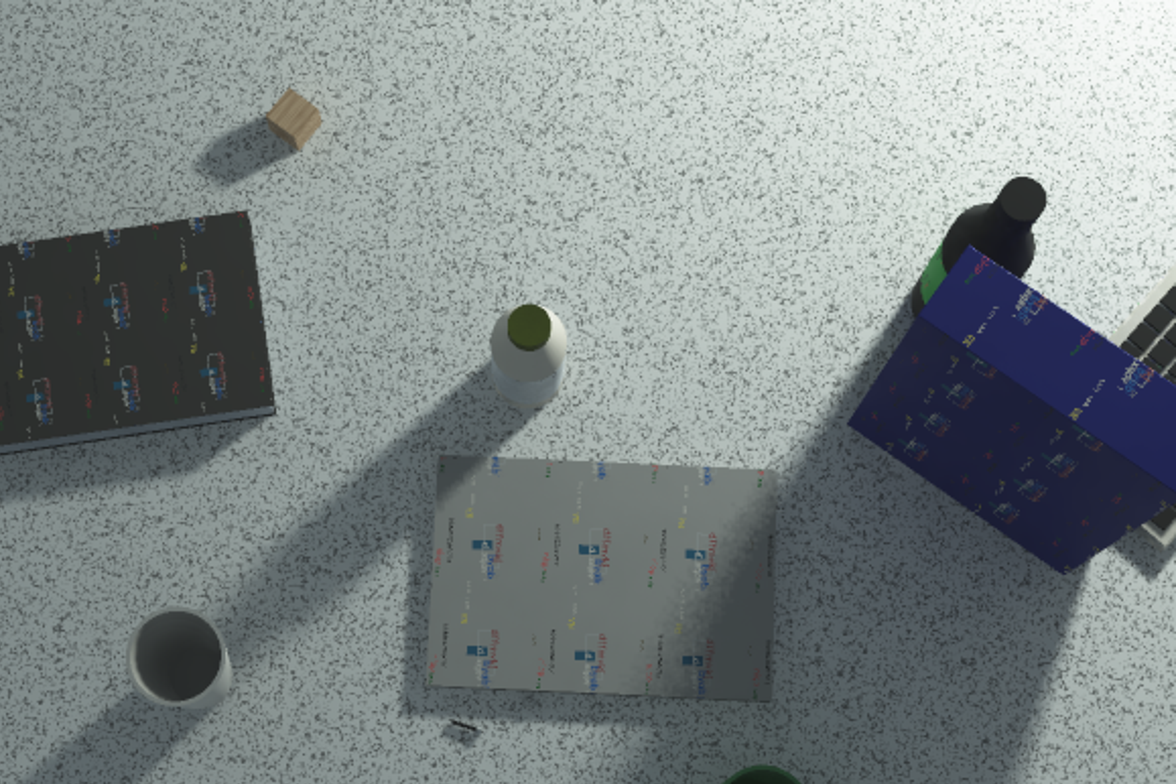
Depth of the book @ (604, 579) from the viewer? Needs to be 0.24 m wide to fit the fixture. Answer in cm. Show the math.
True size ≈ 16.7 cm
Endpoints: (598, 692), (609, 463)
Size in pixels = sqrt((609 - 598)^2 + (692 - 463)^2) = 229 px
Focal length ≈ 2140 px
Depth = focal length * true size / size in pixels = 2140 * 16.7 / 229 = 156.1 cm
